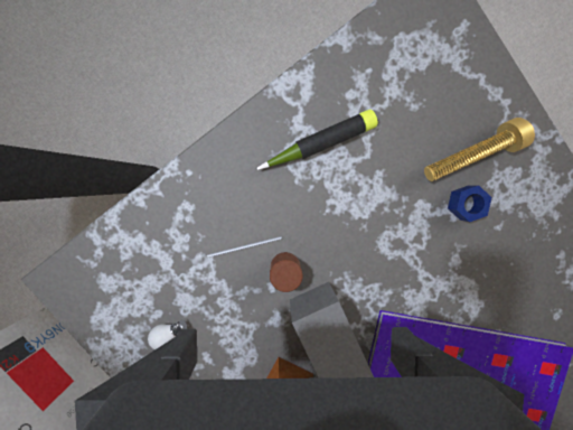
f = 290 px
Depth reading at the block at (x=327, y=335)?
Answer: around 10 inches
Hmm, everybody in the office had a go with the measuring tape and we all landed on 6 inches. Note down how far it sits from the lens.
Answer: 6 inches
